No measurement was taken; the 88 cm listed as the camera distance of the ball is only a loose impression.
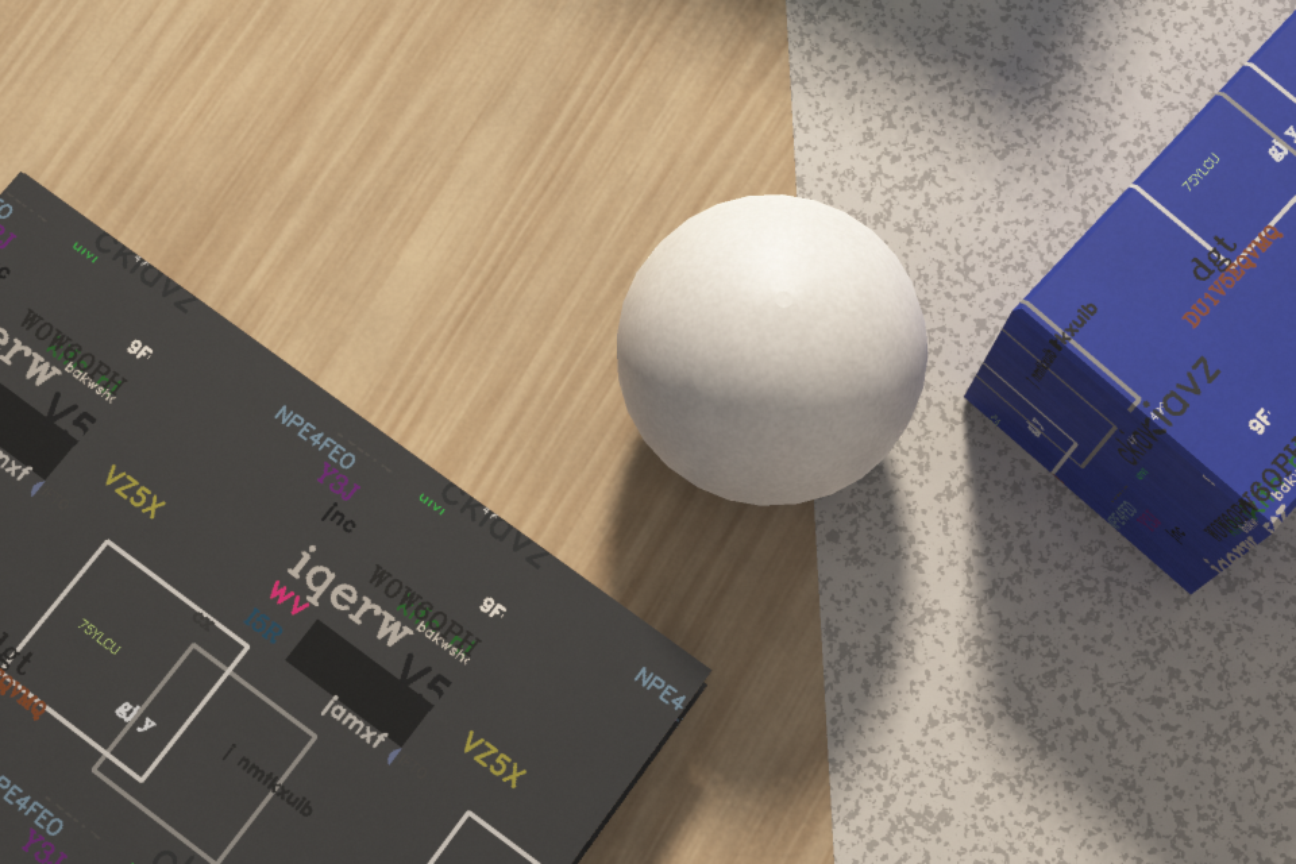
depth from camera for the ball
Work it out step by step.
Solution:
Physical size ~ 4.2 cm
Opposite edges: (617, 358), (927, 341)
Apparent size = sqrt((927 - 617)**2 + (358 - 341)**2) = 310 px
Focal length ~ 2140 px
Depth = focal length * physical size / apparent size = 2140 * 4.2 / 310 = 29.0 cm
